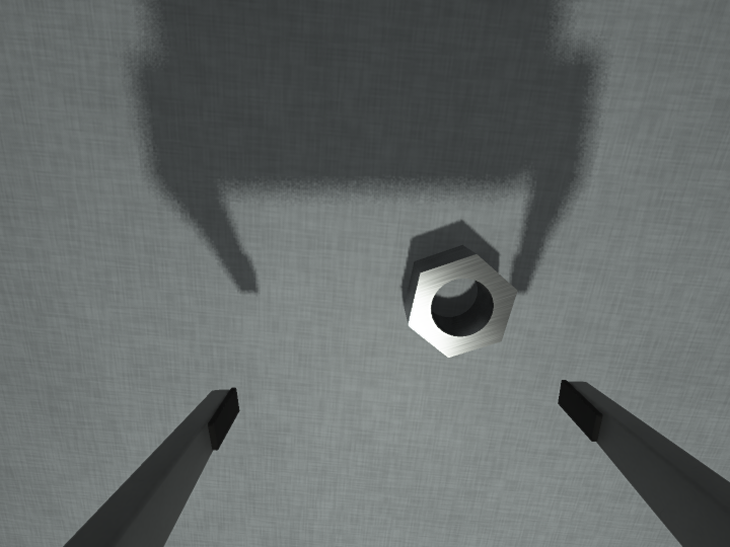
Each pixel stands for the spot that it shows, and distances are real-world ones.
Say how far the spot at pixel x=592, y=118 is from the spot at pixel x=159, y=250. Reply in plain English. About 190 mm.
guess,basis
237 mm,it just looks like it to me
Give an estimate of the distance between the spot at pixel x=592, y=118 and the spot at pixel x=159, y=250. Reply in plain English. Around 190 mm, point to point.
